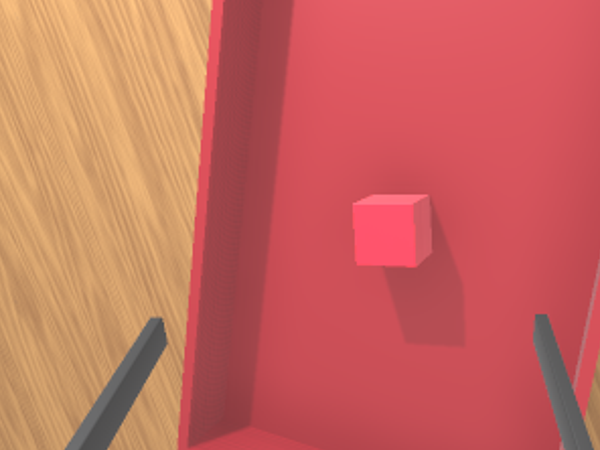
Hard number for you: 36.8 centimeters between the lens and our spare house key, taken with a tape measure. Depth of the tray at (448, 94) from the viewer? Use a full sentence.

Relative to the camera, the tray at (448, 94) sits at a depth of 28.2 centimeters.

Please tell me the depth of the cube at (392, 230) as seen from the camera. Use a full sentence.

The cube at (392, 230) is at a depth of 27.8 centimeters.

